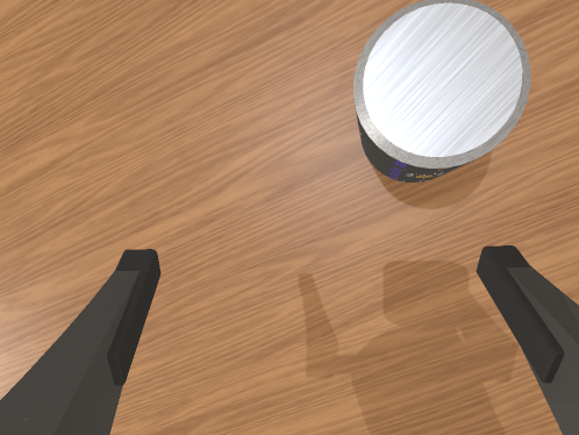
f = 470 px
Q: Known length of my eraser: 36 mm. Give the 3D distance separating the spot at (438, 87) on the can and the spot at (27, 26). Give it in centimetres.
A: 31.8 cm
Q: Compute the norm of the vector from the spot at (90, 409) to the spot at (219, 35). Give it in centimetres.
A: 29.6 cm
